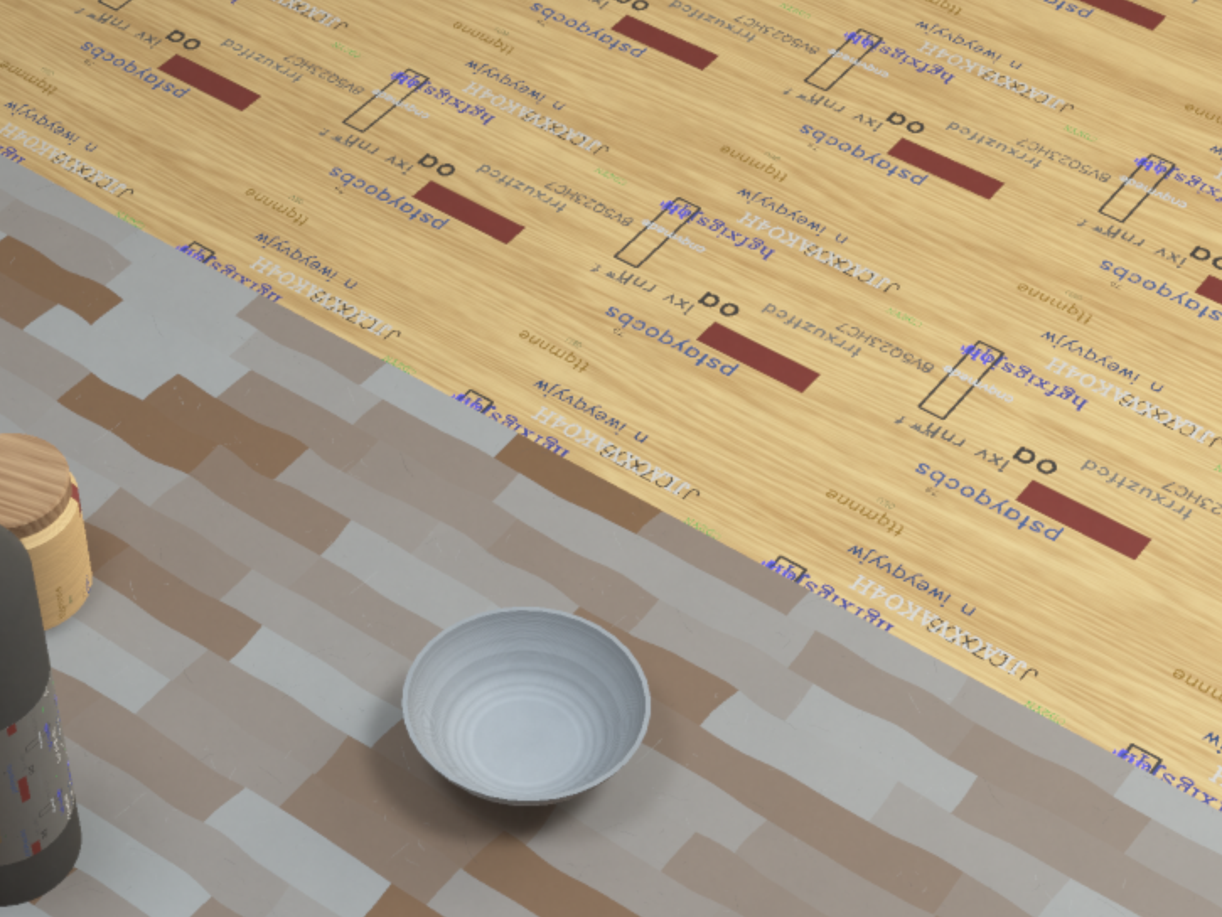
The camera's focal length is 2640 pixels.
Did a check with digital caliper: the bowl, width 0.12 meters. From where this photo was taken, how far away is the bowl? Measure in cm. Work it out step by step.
Real size = 12.0 cm (your figure)
Edges: (403, 706), (649, 706)
Size in pixels = 649 - 403 = 246 px
Depth = focal length * real size / size in pixels = 2640 * 12.0 / 246 = 128.8 cm
